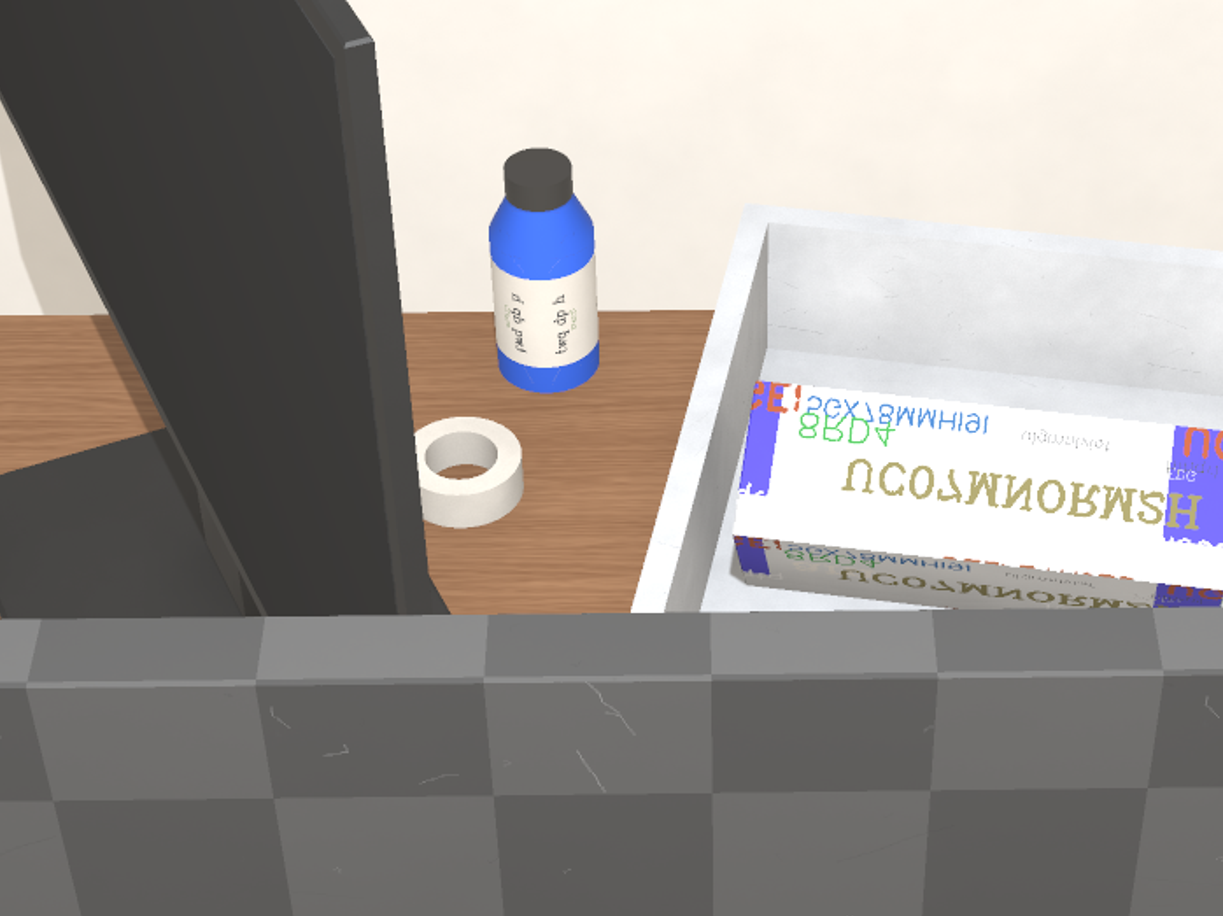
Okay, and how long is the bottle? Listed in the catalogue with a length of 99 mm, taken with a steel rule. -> 99 mm
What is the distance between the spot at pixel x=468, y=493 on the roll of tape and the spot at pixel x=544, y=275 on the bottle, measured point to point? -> approximately 93 mm
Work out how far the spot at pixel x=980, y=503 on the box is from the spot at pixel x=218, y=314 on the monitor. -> approximately 285 mm
